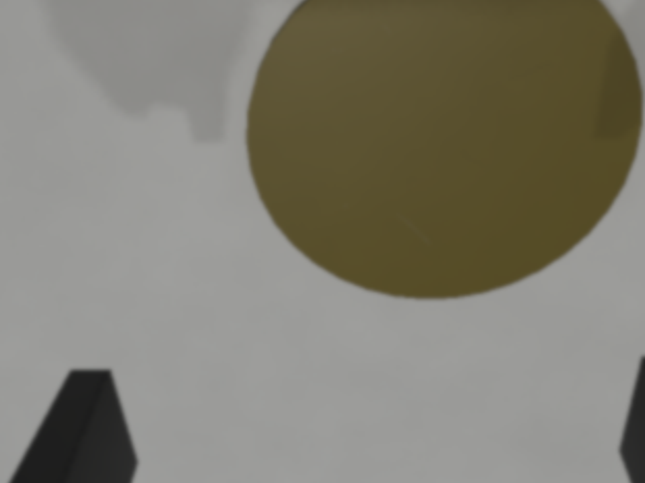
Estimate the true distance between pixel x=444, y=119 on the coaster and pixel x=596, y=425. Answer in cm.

About 13.9 cm.

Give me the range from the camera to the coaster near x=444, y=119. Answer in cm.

About 19 cm.

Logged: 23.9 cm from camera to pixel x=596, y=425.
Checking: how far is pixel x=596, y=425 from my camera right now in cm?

23.9 cm.

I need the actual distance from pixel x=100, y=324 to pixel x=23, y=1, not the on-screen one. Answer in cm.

About 9.3 cm.

